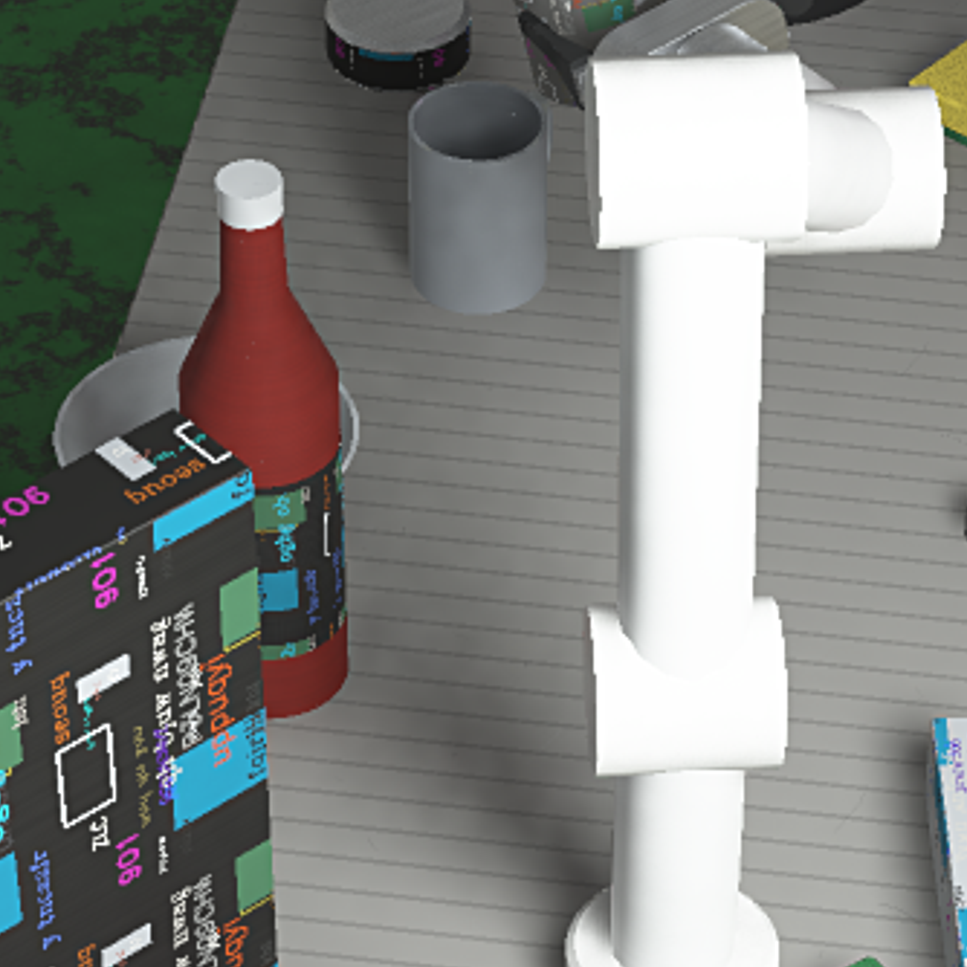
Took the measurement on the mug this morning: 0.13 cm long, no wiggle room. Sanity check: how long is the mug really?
About 0.13 m, going by the photo. Is 0.13 cm a typo?
